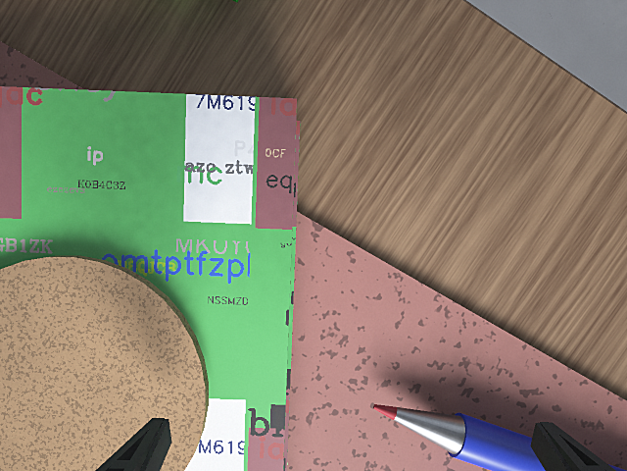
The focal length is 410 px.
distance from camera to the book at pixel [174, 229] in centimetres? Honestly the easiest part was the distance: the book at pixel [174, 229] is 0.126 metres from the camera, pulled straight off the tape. 12.6 cm
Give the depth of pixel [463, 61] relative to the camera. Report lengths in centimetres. 15.6 cm
